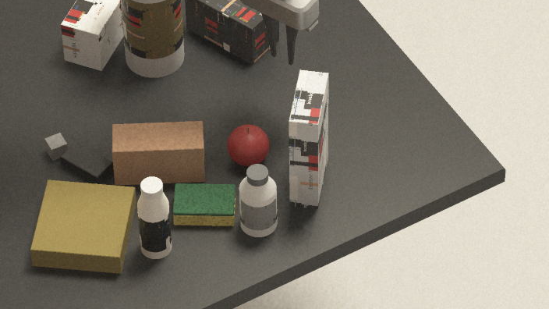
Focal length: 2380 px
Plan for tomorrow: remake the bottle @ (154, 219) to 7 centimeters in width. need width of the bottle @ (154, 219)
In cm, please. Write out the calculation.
Distance from the camera ≈ 324.2 cm
Edge pixels: (138, 218), (169, 216)
Apparent size = √((169 − 138)² + (218 − 216)²) = 31 px
Physical size = distance from the camera × apparent size / focal length = 324.2 × 31 / 2380 = 4.2 cm
